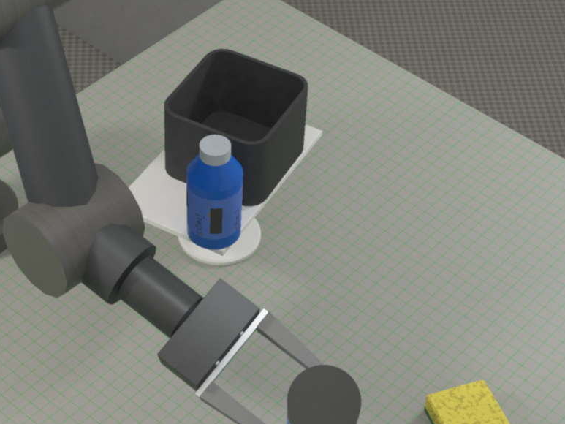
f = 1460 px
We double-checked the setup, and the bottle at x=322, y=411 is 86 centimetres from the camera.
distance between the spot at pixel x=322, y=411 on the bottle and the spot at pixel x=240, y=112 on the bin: 37 centimetres
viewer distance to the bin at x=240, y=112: 117 centimetres
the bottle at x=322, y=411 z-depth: 86 centimetres
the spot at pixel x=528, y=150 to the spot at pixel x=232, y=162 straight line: 35 centimetres
